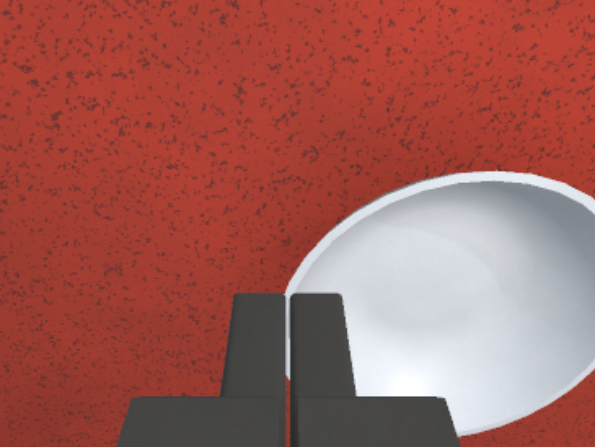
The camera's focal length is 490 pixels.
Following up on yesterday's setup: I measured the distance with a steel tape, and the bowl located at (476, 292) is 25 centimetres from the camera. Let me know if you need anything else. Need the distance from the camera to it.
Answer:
25 centimetres
